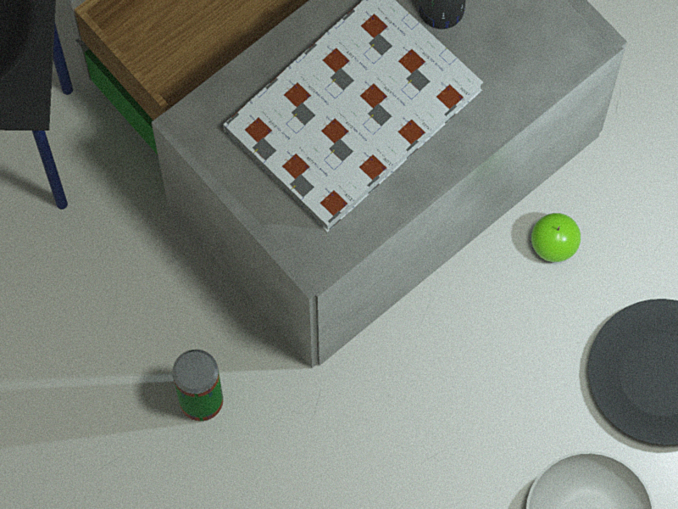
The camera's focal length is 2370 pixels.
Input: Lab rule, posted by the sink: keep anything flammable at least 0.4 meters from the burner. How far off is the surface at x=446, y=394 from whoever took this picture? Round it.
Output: 2.9 meters
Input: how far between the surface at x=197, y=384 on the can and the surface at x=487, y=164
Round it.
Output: 0.4 meters
